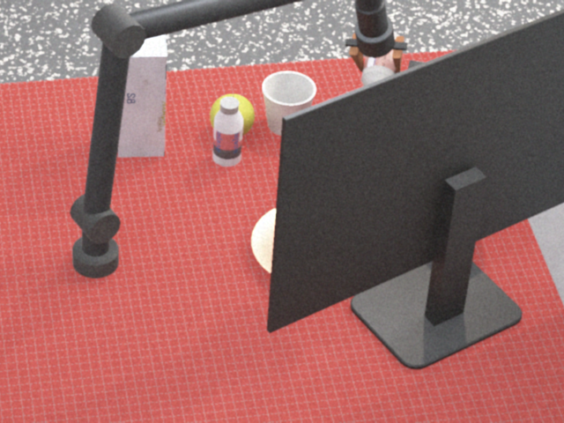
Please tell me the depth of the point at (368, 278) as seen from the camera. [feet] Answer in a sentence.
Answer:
The distance between the lens and the point at (368, 278) is 9 feet.
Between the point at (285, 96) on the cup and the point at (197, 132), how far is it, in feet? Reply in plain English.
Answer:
Straight-line distance, the point at (285, 96) on the cup to the point at (197, 132): 0.5 feet.
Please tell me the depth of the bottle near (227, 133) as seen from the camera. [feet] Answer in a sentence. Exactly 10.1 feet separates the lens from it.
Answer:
The camera is separated from the bottle near (227, 133) by 10.1 feet.
